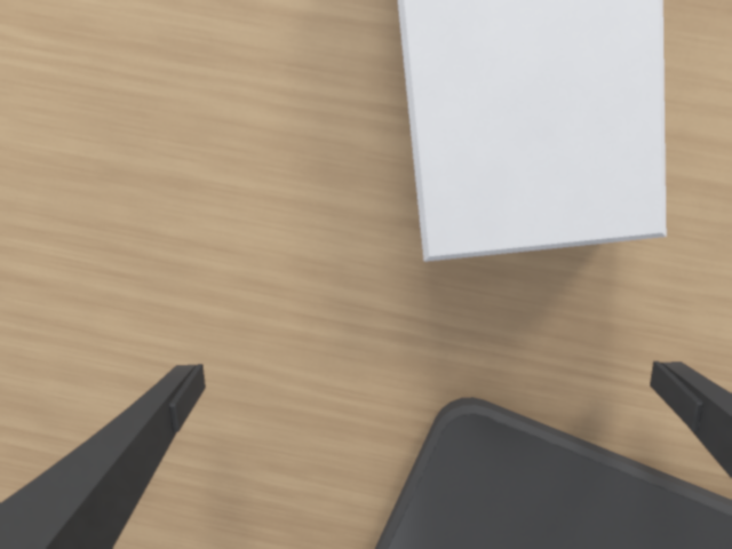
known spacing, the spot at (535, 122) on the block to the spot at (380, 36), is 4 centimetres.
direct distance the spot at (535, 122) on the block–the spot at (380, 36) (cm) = 4
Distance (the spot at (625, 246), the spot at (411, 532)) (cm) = 8
